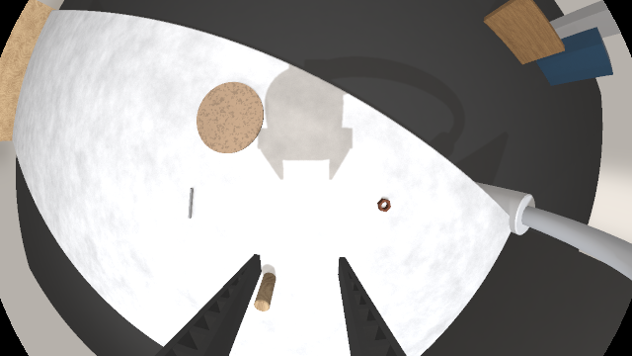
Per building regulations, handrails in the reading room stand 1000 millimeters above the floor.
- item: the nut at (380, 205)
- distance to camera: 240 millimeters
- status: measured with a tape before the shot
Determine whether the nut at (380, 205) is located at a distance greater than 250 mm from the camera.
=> no
